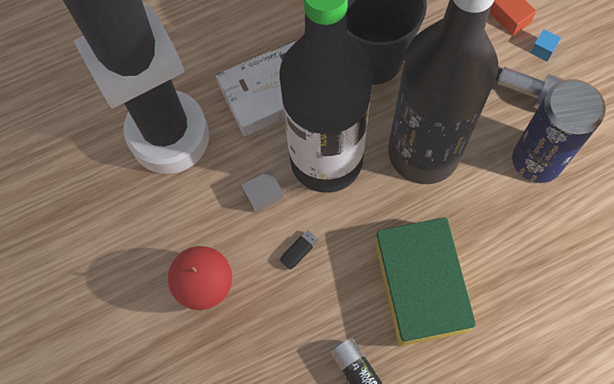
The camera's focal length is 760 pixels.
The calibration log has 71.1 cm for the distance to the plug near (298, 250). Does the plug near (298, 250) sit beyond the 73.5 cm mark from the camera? No
